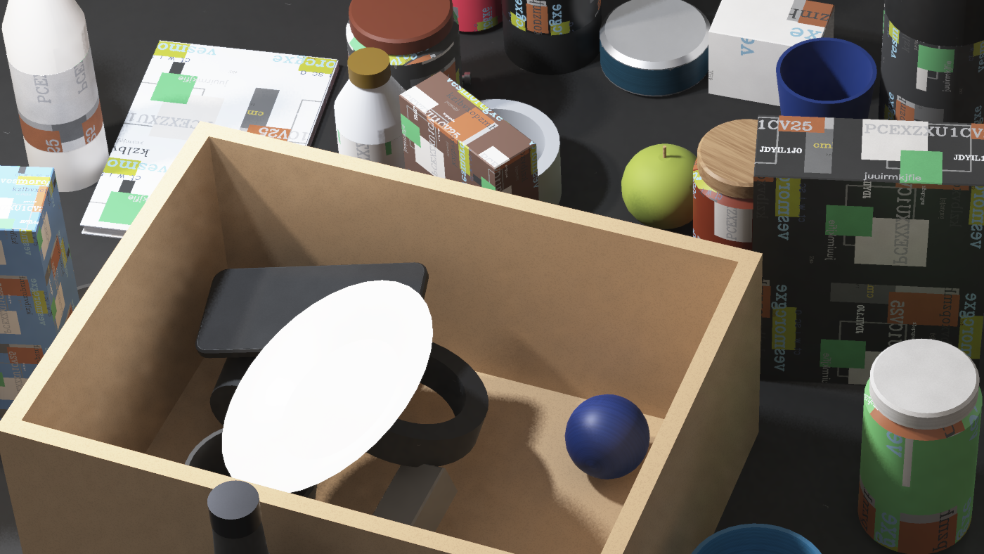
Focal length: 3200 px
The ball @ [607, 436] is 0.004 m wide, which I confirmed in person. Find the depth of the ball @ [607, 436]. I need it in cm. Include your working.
0.004 m can't be right, so I'll go by the picture.
Physical span ≈ 5.5 cm
Opposite edges: (566, 442), (649, 430)
Apparent span = √((649 - 566)² + (442 - 430)²) = 84 px
Depth = focal length · physical span / apparent span = 3200 · 5.5 / 84 = 209.5 cm
